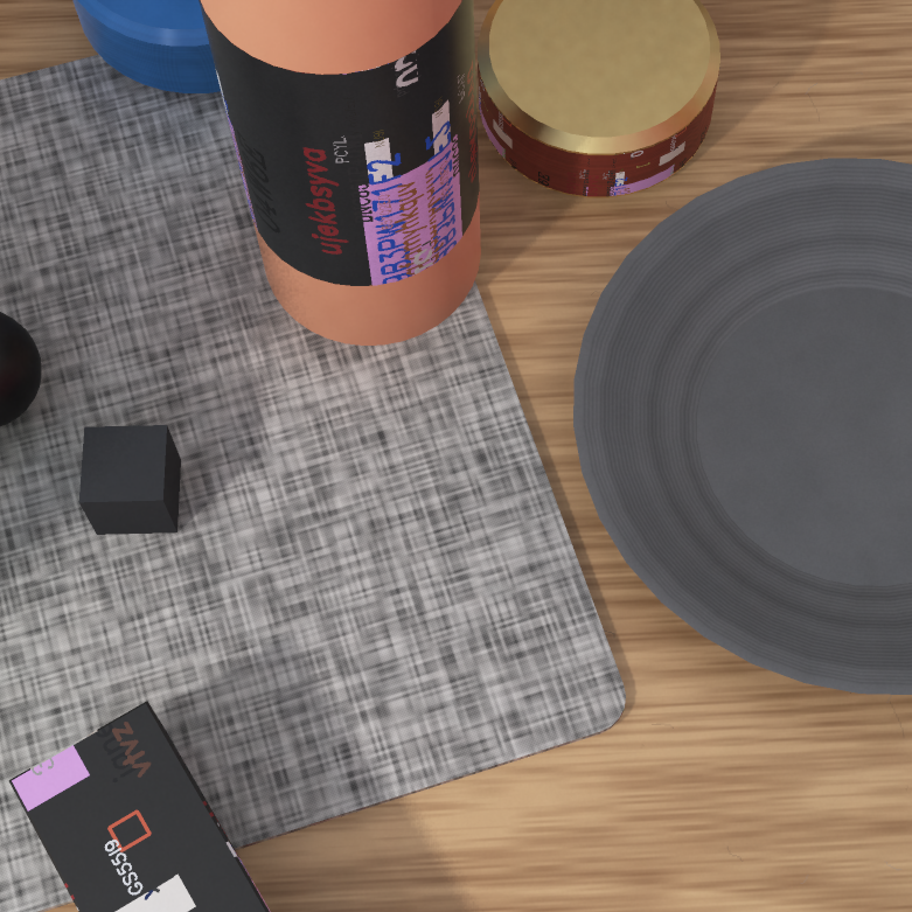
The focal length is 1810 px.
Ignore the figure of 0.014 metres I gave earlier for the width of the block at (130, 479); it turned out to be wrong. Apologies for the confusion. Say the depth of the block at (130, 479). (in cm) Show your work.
Real size ≈ 3.1 cm
Edge pixels: (81, 479), (179, 479)
Size in pixels = 179 − 81 = 98 px
Depth = focal length × real size / size in pixels = 1810 × 3.1 / 98 = 57.3 cm
